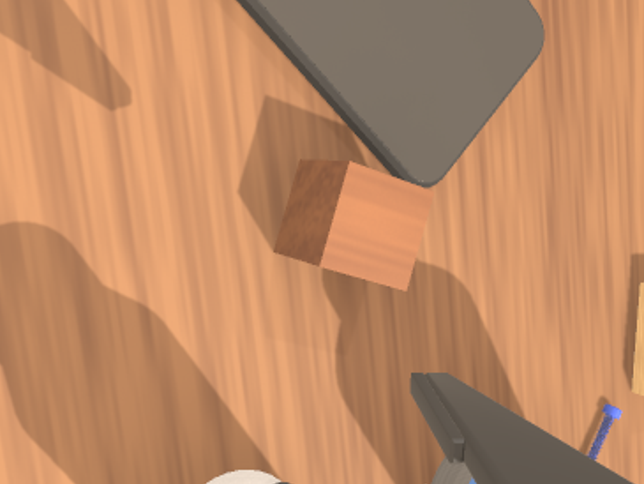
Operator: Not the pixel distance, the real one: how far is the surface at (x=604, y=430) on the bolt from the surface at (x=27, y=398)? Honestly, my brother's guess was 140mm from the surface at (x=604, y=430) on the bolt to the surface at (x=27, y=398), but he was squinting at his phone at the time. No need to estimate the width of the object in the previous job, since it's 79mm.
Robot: 208mm
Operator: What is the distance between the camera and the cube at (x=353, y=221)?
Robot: 195mm
